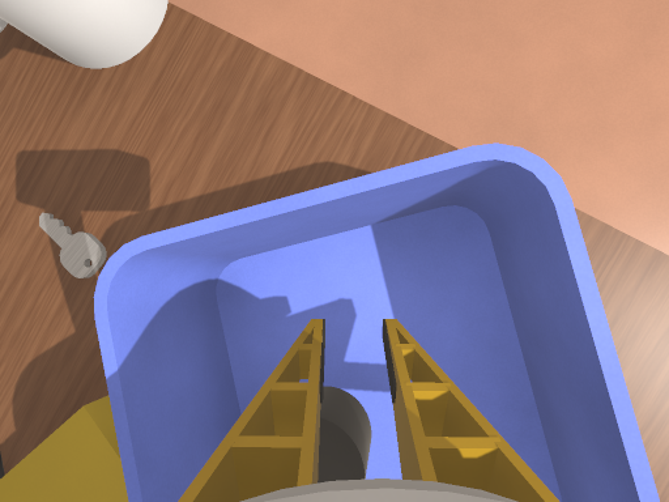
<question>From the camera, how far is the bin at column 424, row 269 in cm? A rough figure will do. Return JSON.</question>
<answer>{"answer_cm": 16}</answer>
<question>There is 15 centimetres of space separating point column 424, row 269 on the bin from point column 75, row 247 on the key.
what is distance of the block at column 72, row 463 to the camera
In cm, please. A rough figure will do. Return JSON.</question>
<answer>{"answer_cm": 15}</answer>
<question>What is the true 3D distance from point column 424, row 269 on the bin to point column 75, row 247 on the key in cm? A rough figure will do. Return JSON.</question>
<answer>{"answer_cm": 15}</answer>
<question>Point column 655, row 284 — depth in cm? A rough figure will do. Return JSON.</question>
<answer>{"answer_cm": 15}</answer>
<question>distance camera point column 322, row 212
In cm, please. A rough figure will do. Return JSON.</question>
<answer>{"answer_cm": 11}</answer>
